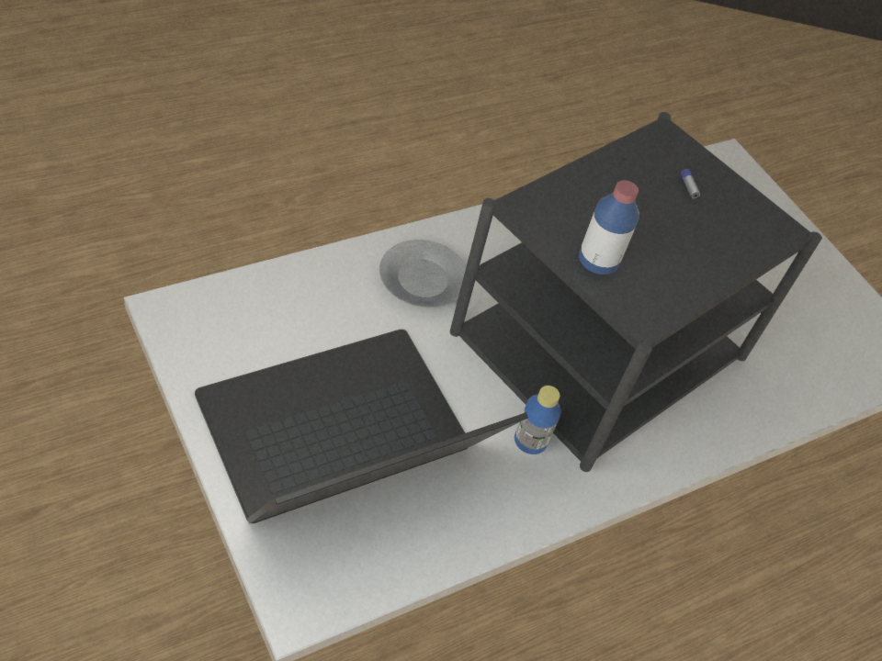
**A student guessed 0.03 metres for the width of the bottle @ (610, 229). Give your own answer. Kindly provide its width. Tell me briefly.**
Around 0.06 metres across.

